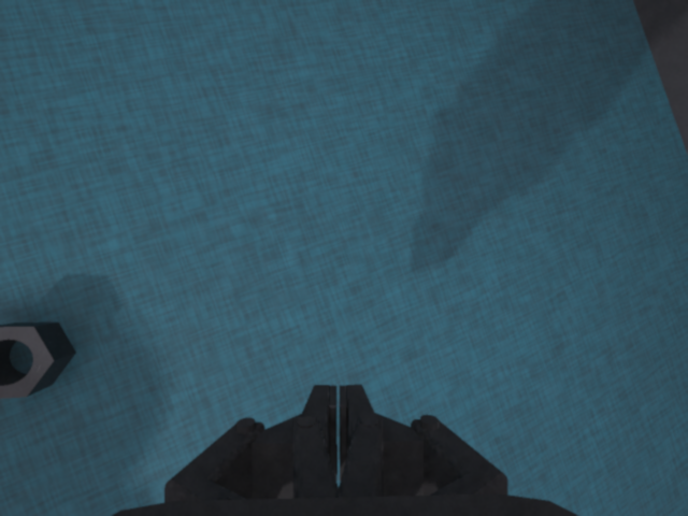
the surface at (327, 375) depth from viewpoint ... 14.9 cm
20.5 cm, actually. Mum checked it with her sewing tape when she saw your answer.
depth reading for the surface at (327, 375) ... 20.5 cm
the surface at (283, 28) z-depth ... 21.7 cm
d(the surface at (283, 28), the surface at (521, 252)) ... 25.5 cm
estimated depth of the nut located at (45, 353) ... 15.4 cm
